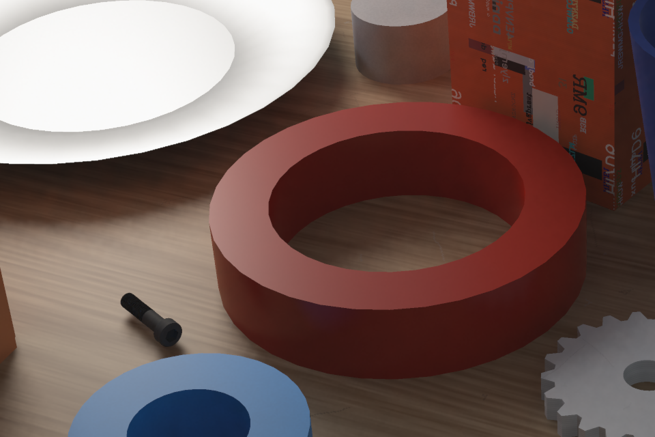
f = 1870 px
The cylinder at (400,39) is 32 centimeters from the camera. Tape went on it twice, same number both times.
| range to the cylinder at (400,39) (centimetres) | 32 |
